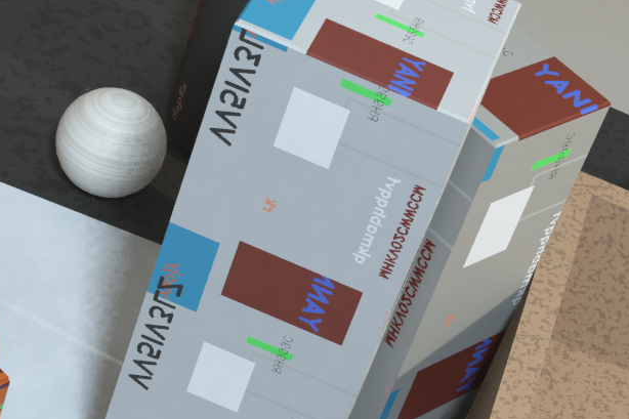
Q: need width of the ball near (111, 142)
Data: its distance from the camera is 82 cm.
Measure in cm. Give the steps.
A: Depth ≈ 82.0 cm (given)
Endpoints: (58, 125), (163, 160)
Size in the image = √((163 - 58)² + (160 - 125)²) = 111 px
Focal length ≈ 2290 px
Physical size = depth · size in the image / focal length = 82.0 · 111 / 2290 = 4.0 cm
